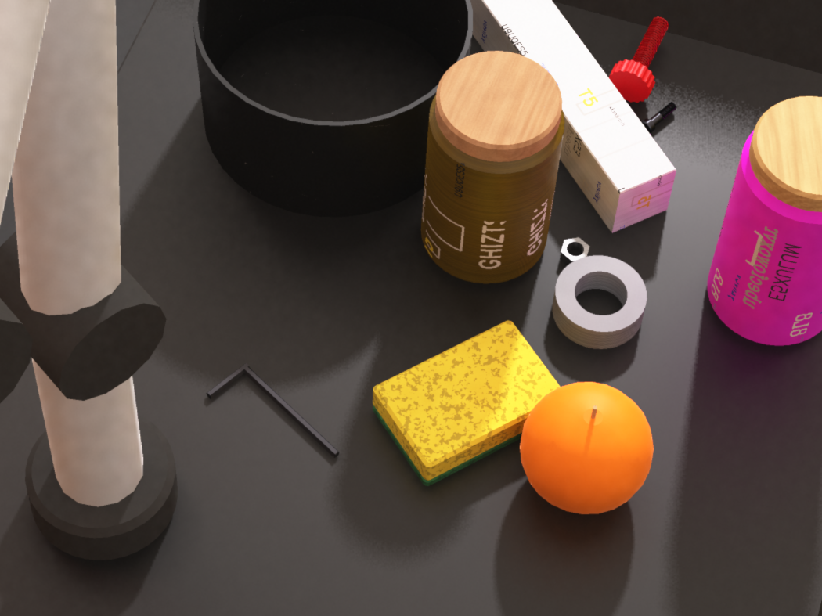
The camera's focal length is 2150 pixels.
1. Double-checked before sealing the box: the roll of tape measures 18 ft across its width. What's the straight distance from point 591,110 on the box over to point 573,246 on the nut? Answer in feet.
0.3 ft
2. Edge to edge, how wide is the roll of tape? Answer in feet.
That 18 ft doesn't fit this picture. I'd estimate 0.2 ft.
